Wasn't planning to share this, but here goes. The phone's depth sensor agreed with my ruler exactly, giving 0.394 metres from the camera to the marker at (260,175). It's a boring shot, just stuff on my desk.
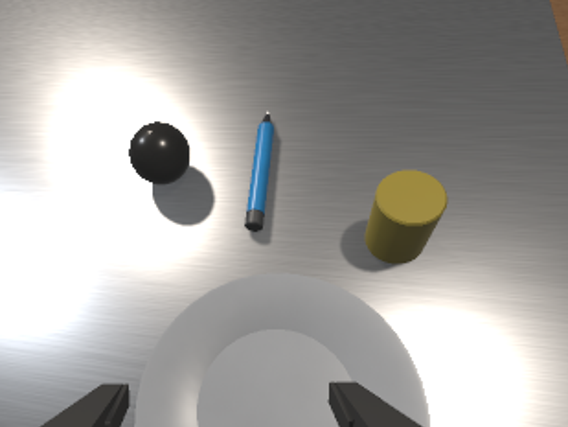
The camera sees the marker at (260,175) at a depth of 0.394 metres.
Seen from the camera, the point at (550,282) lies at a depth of 0.343 metres.
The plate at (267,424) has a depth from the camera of 0.283 metres.
